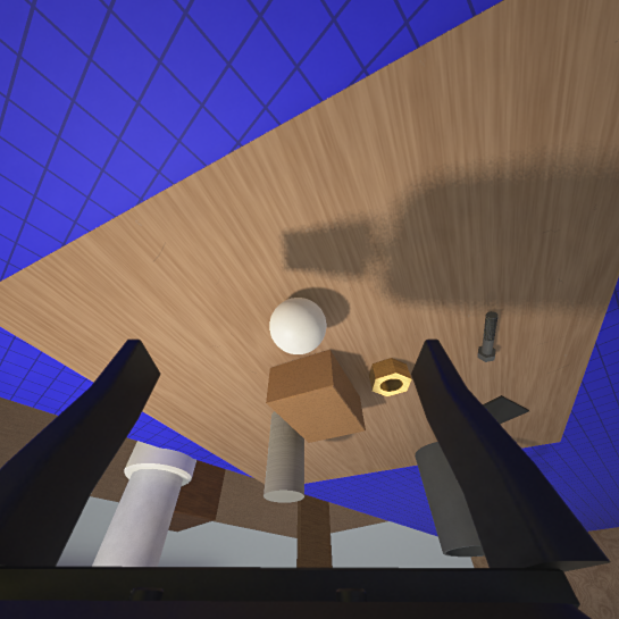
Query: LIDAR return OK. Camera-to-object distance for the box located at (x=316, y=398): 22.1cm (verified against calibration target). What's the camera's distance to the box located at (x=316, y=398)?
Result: 22.1cm
